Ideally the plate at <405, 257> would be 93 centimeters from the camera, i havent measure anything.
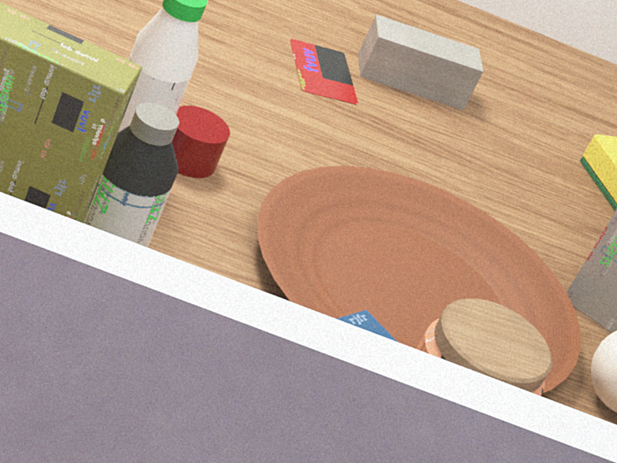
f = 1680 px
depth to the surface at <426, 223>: 135 centimeters
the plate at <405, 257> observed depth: 131 centimeters
